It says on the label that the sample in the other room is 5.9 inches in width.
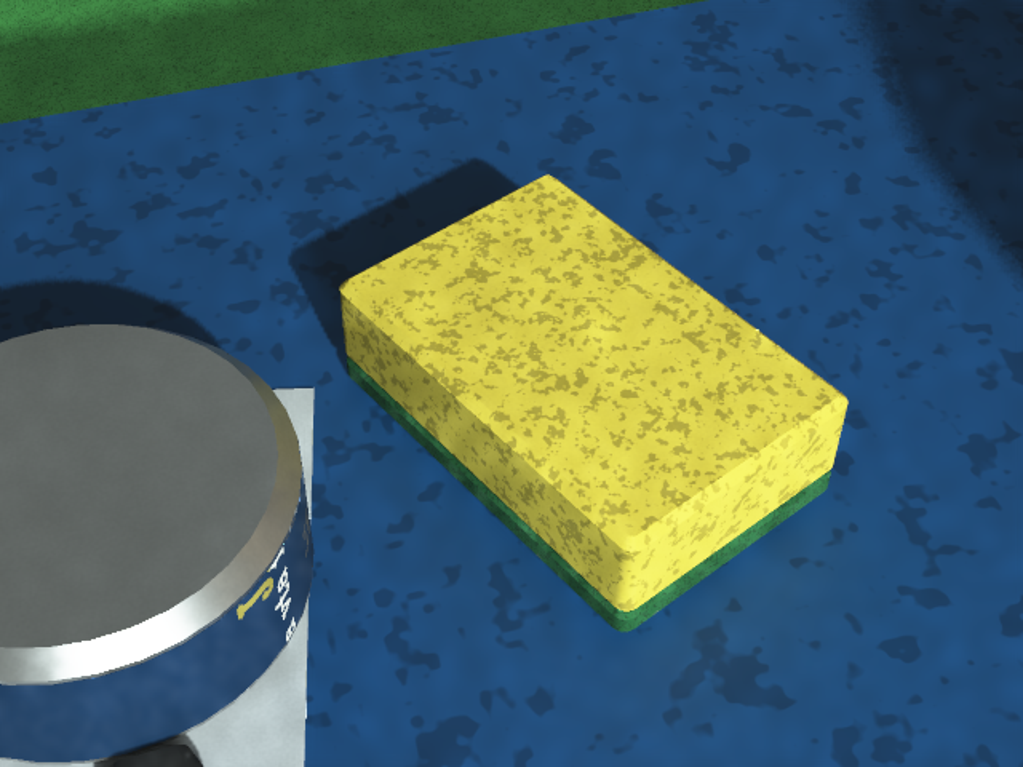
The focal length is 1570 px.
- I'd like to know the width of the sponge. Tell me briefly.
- Close to 2.5 inches.
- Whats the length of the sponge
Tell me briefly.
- Around 3.8 inches long.
